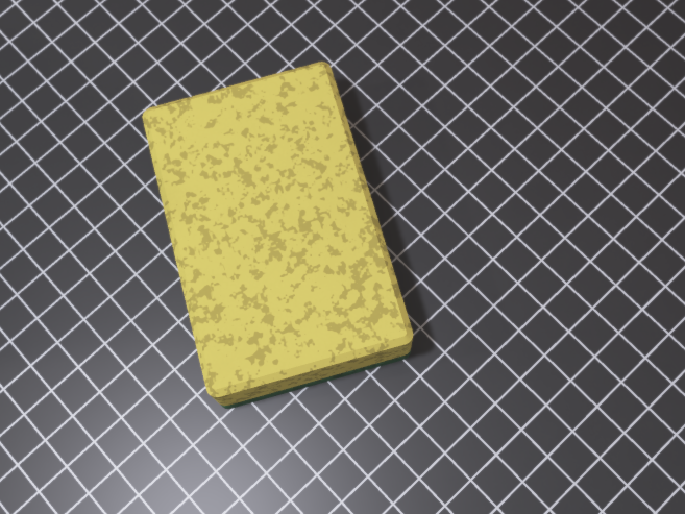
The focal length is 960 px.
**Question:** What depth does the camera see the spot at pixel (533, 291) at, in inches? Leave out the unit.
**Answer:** 12.2

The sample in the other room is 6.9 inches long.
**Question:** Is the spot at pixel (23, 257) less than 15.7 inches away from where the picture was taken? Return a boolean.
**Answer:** True

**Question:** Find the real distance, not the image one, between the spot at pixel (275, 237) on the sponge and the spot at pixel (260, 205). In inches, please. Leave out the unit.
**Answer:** 0.4

